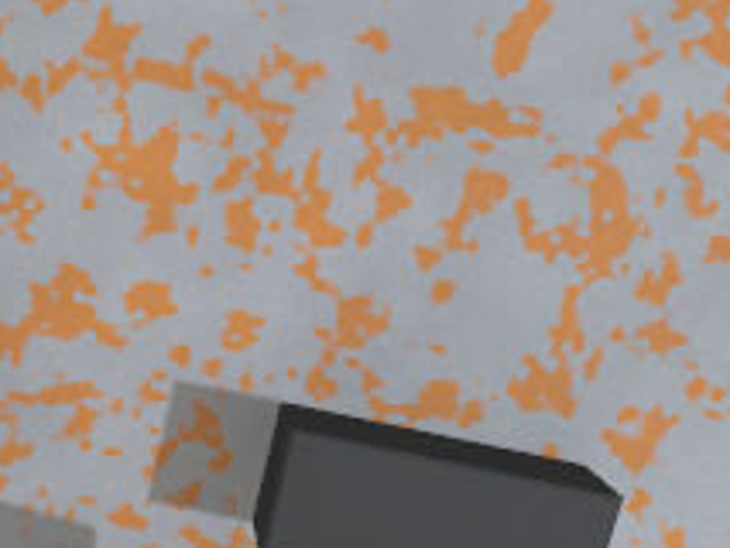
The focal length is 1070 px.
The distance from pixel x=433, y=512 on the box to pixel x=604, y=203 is 6.9 cm.
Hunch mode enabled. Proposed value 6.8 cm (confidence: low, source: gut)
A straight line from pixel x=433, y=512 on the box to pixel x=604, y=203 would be 6.9 cm long.
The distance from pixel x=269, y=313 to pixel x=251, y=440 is 2.6 cm.
